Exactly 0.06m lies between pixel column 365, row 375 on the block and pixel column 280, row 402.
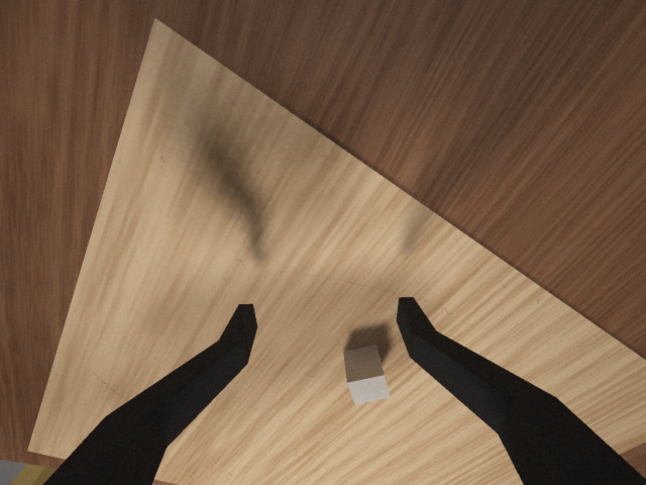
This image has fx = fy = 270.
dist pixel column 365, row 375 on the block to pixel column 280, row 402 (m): 0.06
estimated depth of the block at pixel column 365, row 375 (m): 0.12
